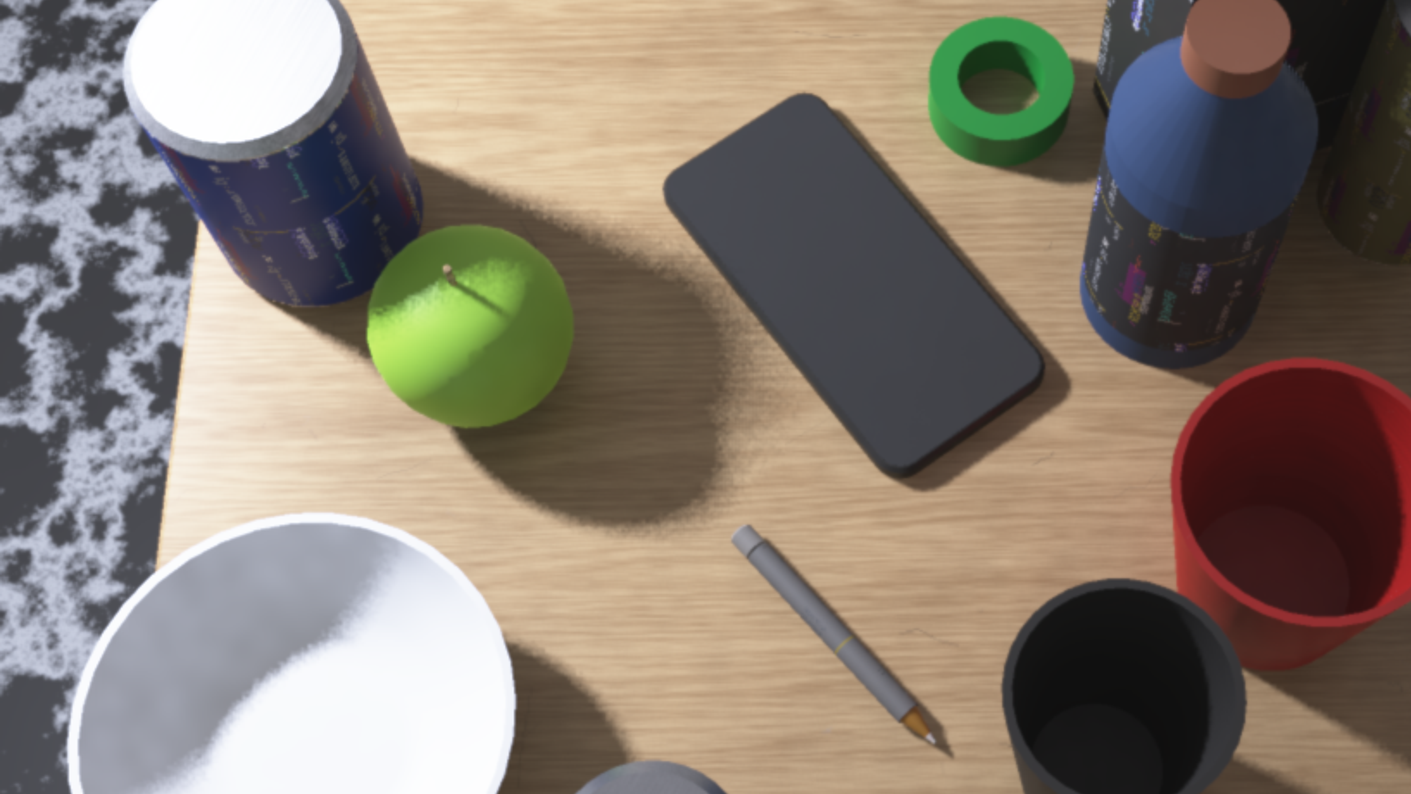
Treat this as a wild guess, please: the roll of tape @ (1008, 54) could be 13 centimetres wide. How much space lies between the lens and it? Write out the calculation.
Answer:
Real size ≈ 5.2 cm
Edge pixels: (928, 92), (1072, 92)
Size in pixels = 1072 − 928 = 144 px
Focal length ≈ 2070 px
Depth = focal length × real size / size in pixels = 2070 × 5.2 / 144 = 74.8 cm
